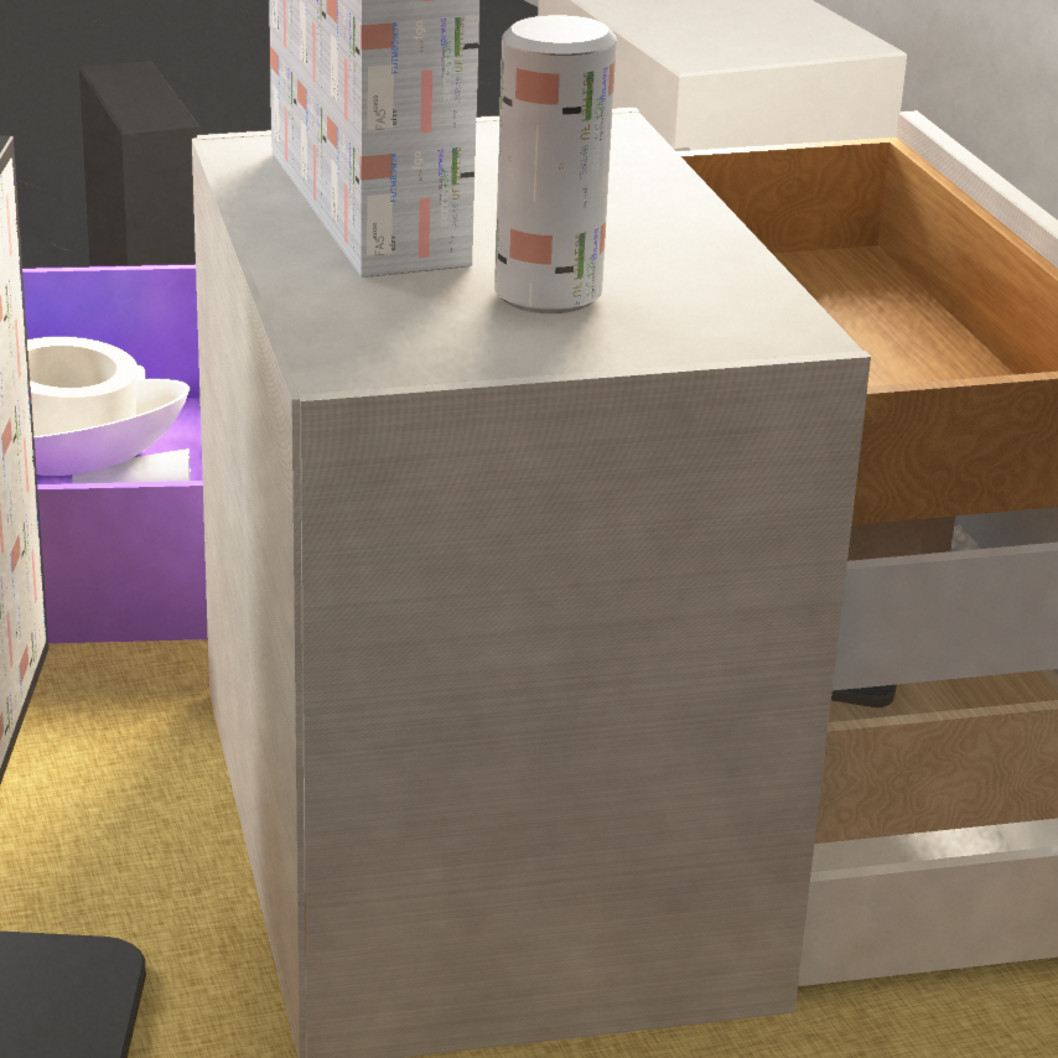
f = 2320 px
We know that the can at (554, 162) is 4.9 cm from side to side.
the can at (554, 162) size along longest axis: 13.2 cm.
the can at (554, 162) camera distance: 102.9 cm.
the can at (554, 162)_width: 4.9 cm.
